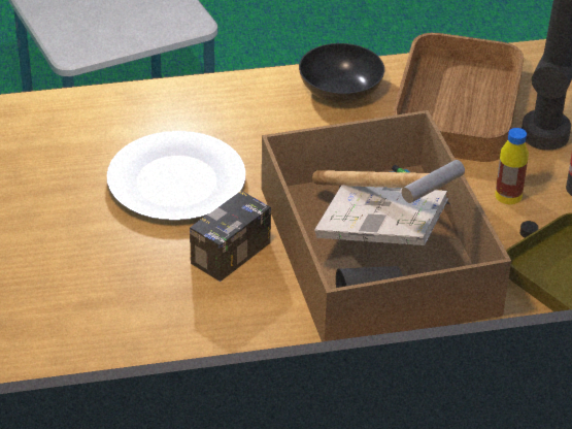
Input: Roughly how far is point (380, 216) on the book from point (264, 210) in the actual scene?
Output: Around 0.2 meters, point to point.
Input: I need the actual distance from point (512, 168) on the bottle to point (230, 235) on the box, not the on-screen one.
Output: It comes to 0.51 meters.
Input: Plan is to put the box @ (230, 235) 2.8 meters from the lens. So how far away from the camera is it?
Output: Its depth is about 2.55 meters.
